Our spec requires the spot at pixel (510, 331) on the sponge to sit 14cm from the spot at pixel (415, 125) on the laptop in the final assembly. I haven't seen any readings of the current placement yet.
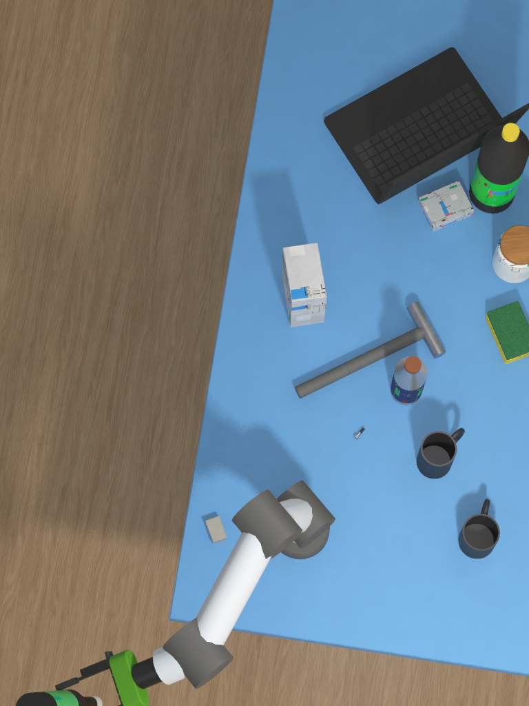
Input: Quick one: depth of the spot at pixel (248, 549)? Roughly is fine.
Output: 349cm.
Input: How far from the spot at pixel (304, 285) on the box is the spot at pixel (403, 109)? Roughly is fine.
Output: 48cm.
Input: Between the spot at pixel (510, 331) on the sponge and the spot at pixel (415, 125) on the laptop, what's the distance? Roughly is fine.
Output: 45cm.
